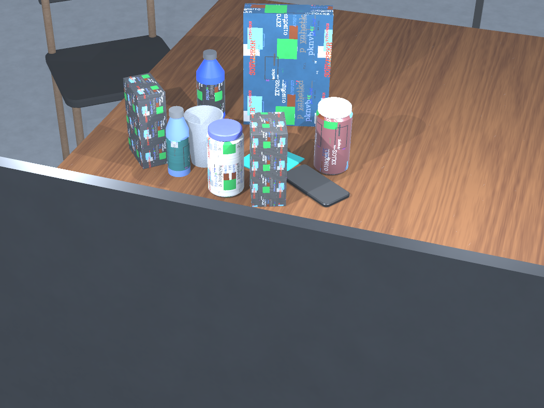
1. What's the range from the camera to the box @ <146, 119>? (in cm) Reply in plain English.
The box @ <146, 119> sits 183 cm from the camera.
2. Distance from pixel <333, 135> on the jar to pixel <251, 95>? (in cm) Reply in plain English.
Taking depth into account, pixel <333, 135> on the jar and pixel <251, 95> are 27 cm apart.
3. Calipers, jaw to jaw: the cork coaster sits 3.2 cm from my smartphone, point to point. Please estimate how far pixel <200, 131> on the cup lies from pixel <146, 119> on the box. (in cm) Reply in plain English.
In the real scene, pixel <200, 131> on the cup and pixel <146, 119> on the box are separated by 11 cm, point to point.
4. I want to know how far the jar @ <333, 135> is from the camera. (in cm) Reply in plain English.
The jar @ <333, 135> has a depth from the camera of 183 cm.
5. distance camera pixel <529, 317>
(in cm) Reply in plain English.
The distance from the camera to pixel <529, 317> is 99 cm.
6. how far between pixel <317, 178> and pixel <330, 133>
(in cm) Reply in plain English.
The distance from pixel <317, 178> to pixel <330, 133> is 10 cm.
